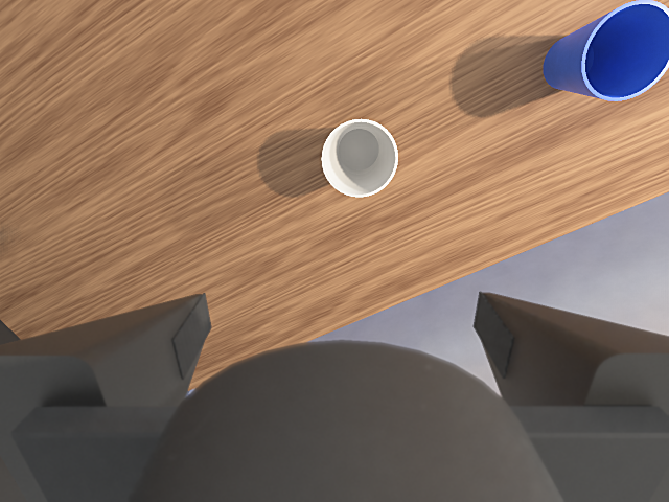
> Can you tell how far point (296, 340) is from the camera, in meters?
0.58 m.
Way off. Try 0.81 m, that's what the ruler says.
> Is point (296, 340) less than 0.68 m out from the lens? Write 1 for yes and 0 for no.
0
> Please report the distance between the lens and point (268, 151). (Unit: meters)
0.64 m.
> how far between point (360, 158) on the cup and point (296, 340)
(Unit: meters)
0.43 m.
